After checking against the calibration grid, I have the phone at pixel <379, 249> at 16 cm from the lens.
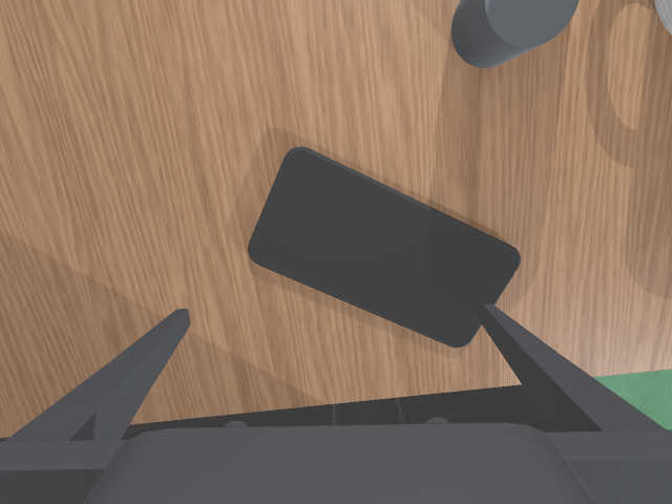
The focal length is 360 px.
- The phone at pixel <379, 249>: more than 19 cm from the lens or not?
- Nope
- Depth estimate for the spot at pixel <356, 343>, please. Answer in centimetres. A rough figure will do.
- 18 cm
